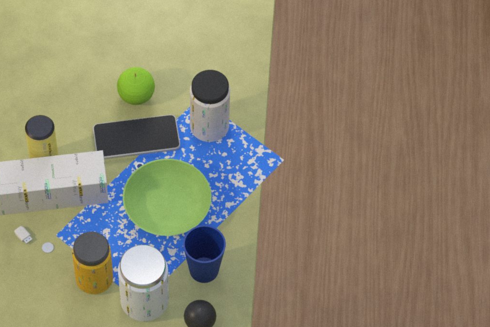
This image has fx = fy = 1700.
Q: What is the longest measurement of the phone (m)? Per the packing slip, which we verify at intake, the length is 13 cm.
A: 0.13
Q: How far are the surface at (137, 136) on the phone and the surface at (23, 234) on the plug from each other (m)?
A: 0.24
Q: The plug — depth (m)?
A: 2.57
